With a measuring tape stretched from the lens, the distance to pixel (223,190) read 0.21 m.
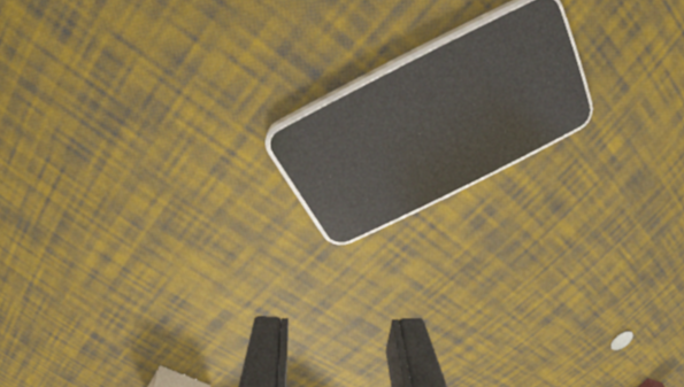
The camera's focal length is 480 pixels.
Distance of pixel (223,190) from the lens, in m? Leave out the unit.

0.21

